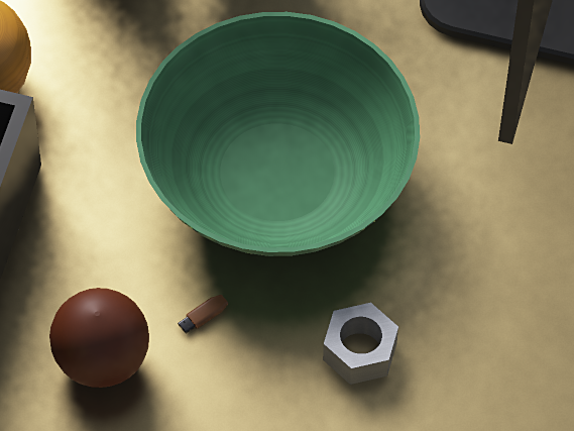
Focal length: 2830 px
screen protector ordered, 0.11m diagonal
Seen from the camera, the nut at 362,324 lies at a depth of 1.63m.
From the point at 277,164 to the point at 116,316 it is 0.17m.
